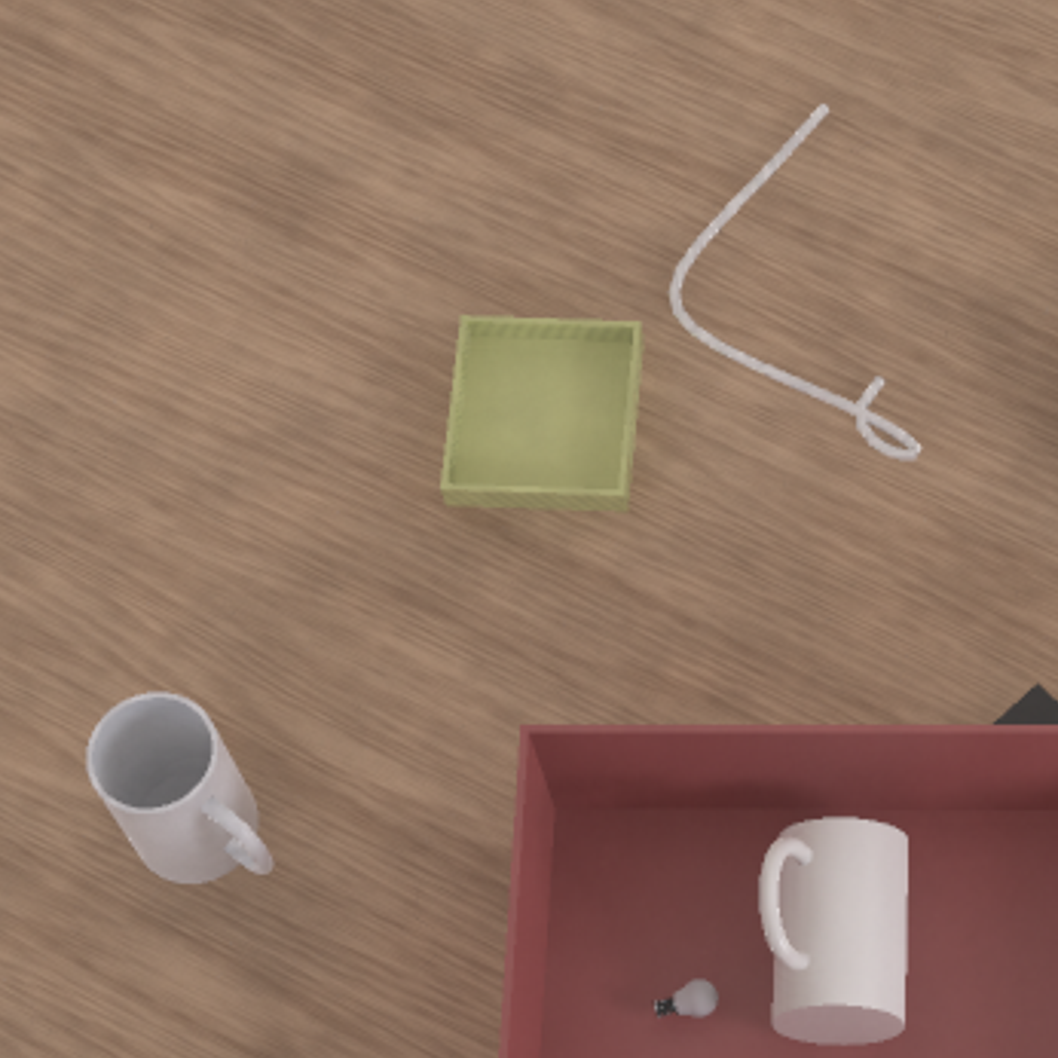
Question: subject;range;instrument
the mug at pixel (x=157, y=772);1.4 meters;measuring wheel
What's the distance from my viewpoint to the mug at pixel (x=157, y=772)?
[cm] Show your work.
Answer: Depth ~ 140.0 cm, as given
There's nothing to calculate: the depth is 140.0 cm.
